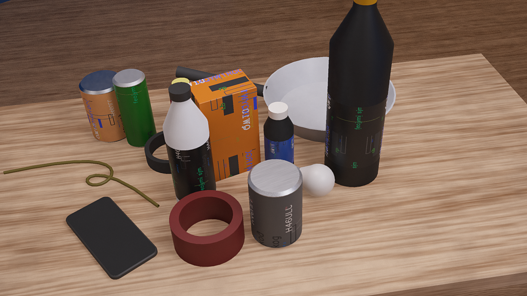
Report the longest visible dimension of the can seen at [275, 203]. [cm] about 12.6 cm
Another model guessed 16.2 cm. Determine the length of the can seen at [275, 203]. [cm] about 12.6 cm
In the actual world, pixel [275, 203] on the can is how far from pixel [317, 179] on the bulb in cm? about 12.6 cm
